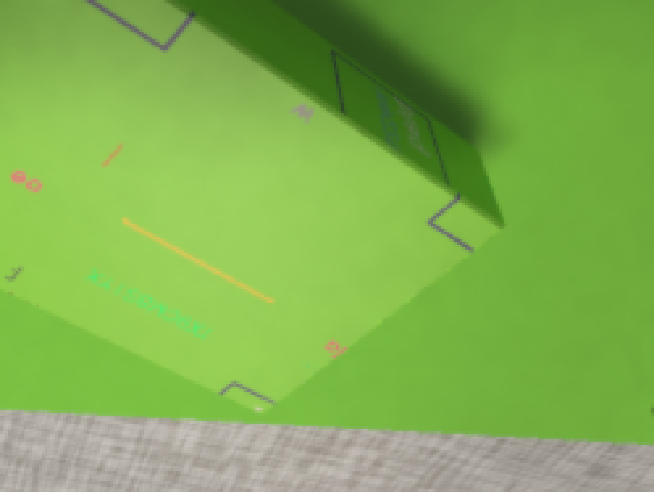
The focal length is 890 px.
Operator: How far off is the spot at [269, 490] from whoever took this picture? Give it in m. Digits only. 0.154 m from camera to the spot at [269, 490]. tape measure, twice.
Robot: 0.154
